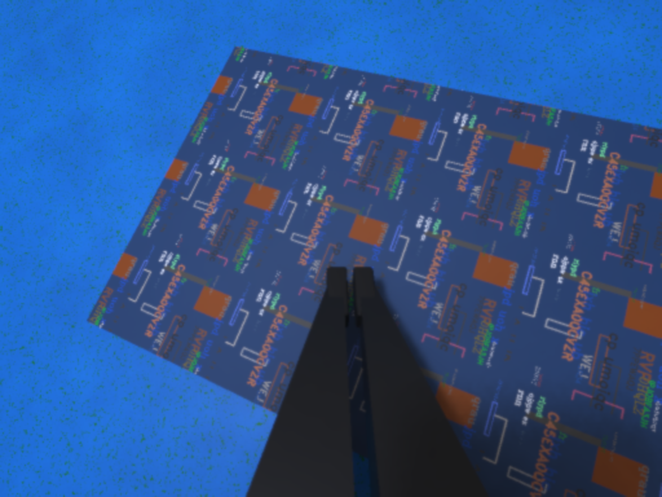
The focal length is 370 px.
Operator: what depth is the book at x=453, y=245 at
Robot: The depth of the book at x=453, y=245 is 6.1 inches.
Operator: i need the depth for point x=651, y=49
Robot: The distance from the camera to point x=651, y=49 is 7 inches.
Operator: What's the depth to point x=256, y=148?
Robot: The camera is separated from point x=256, y=148 by 7.4 inches.
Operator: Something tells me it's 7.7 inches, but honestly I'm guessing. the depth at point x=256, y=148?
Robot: The z-distance from the camera to point x=256, y=148 is 7.4 inches.
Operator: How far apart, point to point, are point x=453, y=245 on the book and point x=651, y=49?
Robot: Taking depth into account, point x=453, y=245 on the book and point x=651, y=49 are 5.6 inches apart.
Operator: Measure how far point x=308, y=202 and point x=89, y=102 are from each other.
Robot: As the crow flies, point x=308, y=202 to point x=89, y=102 is 6.7 inches.
